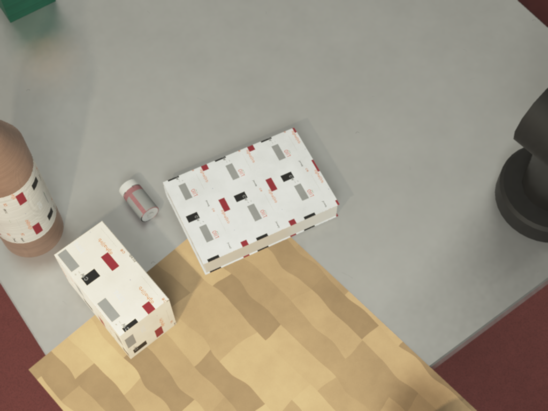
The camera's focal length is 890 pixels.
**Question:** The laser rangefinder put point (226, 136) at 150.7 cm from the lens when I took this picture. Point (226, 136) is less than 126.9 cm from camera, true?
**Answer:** No

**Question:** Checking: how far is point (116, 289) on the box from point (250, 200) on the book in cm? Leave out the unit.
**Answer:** 26.3

